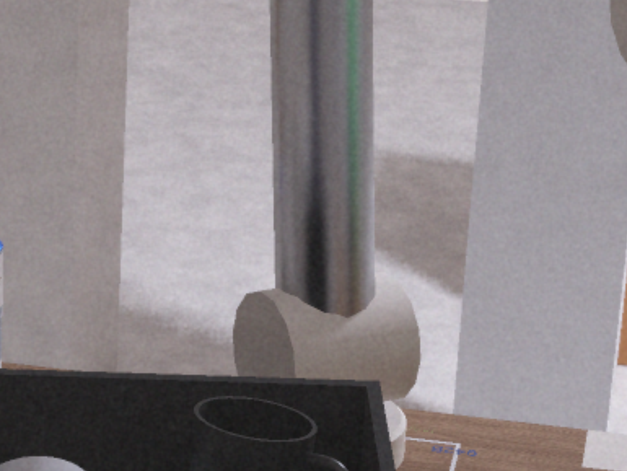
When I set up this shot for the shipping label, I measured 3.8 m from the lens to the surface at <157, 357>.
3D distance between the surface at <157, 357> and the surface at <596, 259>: 0.88 m
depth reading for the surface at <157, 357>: 3.8 m
